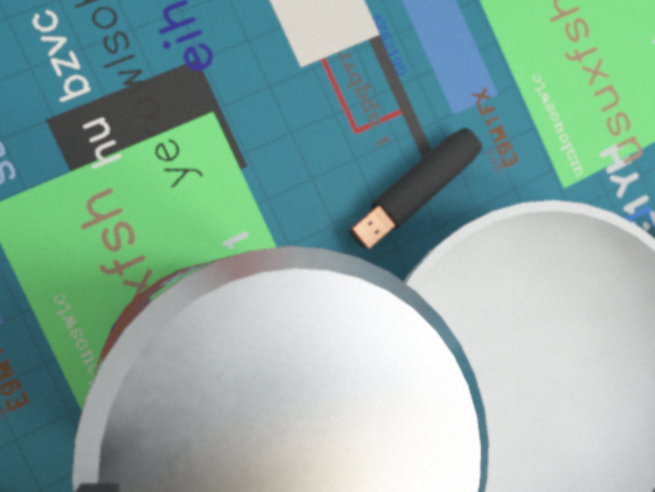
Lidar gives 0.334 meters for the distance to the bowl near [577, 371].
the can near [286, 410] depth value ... 0.158 meters
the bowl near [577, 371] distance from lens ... 0.334 meters
